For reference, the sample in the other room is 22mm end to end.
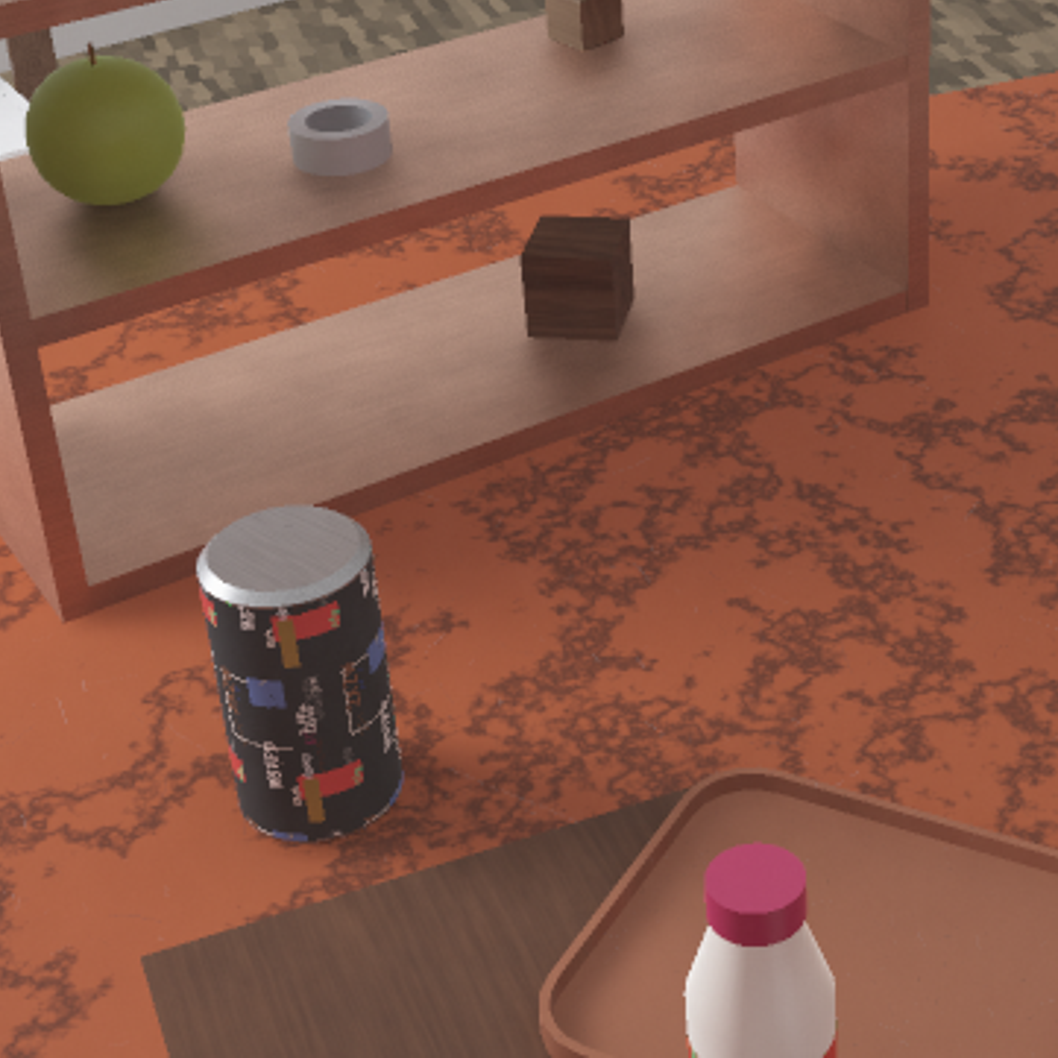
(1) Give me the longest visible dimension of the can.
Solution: Looks like 133mm.
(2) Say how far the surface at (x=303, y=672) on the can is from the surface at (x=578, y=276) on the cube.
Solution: About 389mm apart.
